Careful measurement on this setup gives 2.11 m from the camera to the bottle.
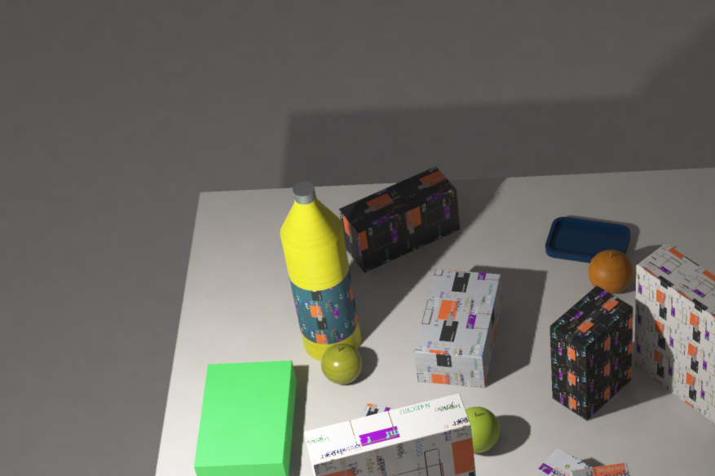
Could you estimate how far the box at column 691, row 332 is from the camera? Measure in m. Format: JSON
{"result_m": 2.05}
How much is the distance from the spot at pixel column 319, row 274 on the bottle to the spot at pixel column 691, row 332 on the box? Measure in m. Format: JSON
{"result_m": 0.49}
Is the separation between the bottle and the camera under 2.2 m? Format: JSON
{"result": true}
